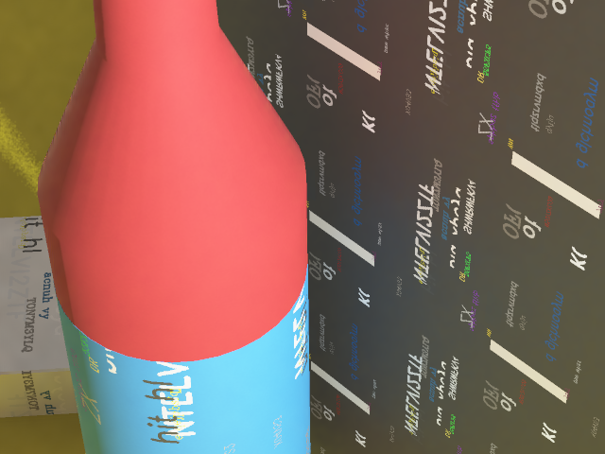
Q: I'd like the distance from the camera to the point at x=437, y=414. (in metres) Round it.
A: approx. 0.51 m
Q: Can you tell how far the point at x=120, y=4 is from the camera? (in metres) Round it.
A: approx. 0.38 m
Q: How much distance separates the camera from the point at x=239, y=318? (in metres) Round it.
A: approx. 0.44 m
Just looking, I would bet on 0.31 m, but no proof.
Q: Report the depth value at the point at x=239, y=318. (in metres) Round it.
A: approx. 0.44 m
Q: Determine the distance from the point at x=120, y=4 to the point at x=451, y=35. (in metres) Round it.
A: approx. 0.08 m
